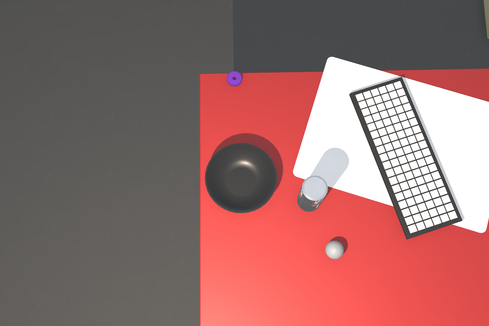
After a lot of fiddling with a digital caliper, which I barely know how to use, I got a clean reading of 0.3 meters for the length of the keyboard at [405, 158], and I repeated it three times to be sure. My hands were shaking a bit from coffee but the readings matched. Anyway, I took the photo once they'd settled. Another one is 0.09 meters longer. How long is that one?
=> That comes to 0.39 meters.
